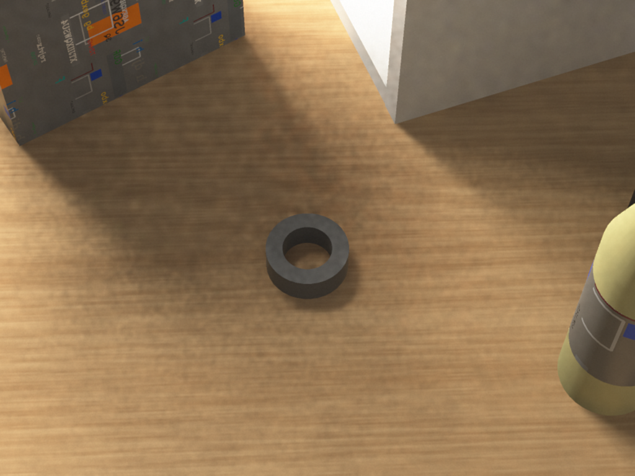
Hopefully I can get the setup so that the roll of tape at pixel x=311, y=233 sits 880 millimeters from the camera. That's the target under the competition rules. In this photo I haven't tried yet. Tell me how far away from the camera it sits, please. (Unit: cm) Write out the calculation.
Real size ≈ 5.2 cm
Edges: (266, 255), (348, 255)
Size in the image = 348 - 266 = 82 px
Focal length ≈ 1250 px
Distance from the camera = focal length × real size / size in the image = 1250 × 5.2 / 82 = 79.3 cm
